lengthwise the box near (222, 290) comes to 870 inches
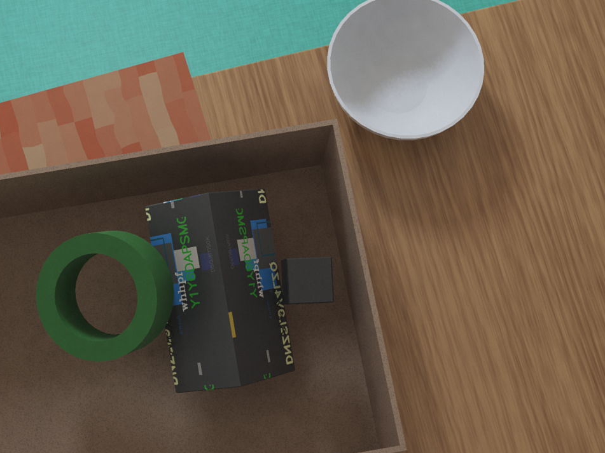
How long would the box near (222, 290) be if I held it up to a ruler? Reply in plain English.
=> It looks closer to 6.6 inches, so I'd double-check that 870 inches.
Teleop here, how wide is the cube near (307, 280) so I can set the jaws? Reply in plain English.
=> My estimate is 1.7 inches.
